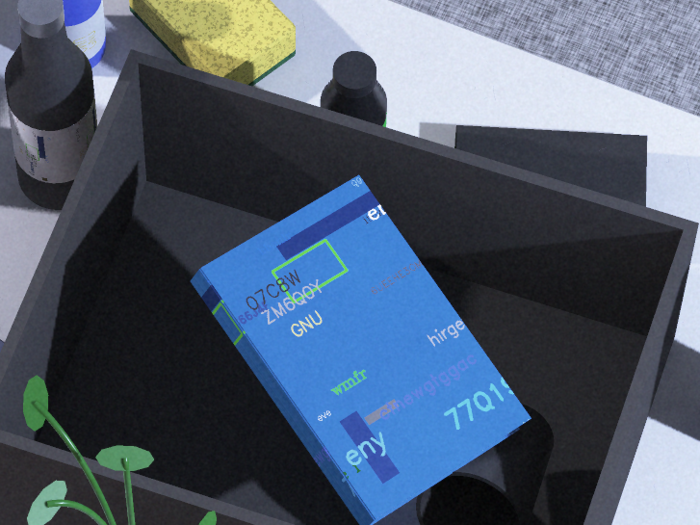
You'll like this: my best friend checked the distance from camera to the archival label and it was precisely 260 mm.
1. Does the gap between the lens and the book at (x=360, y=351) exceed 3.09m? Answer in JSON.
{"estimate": false}
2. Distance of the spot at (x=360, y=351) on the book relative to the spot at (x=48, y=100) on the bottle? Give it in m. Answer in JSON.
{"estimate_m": 0.29}
